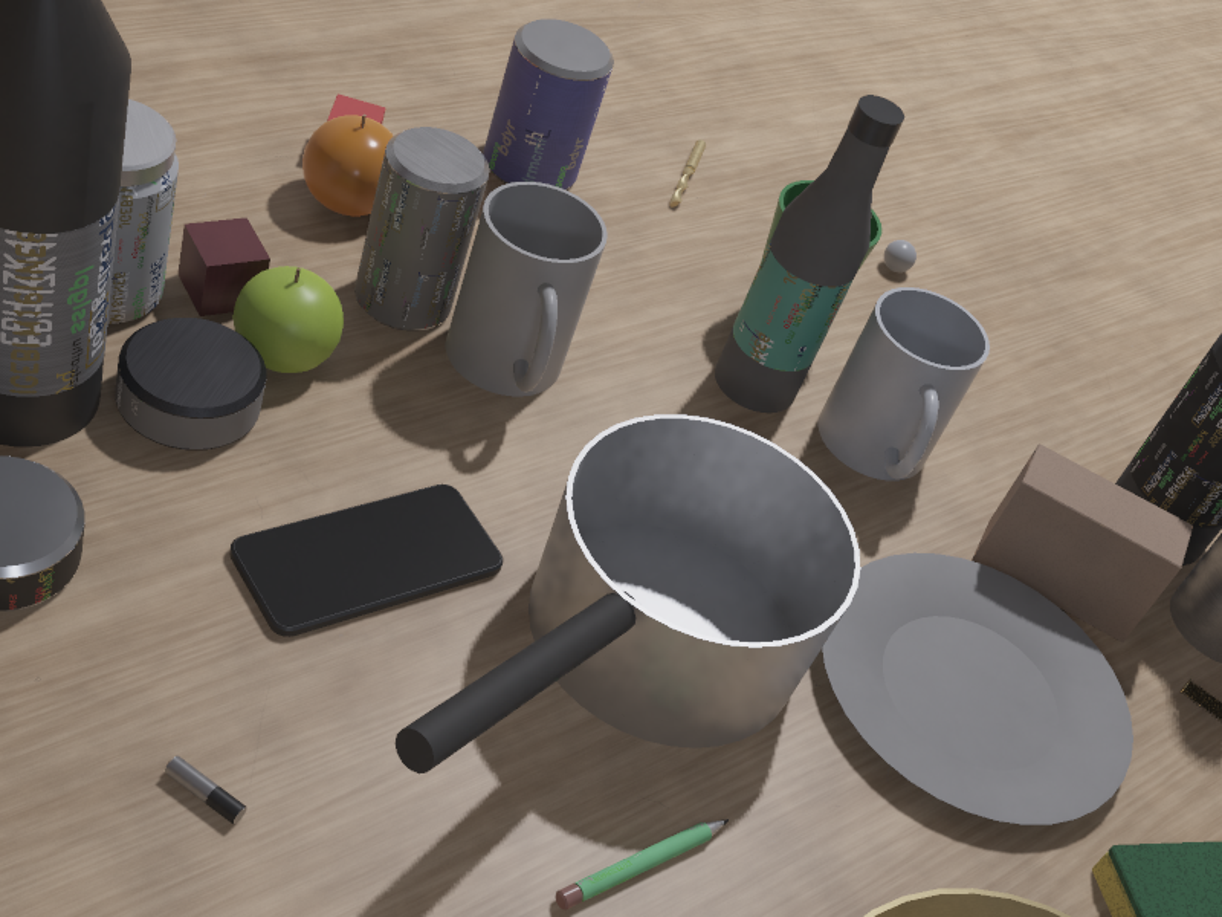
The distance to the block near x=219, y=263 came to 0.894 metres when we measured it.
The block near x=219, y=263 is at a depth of 0.894 metres.
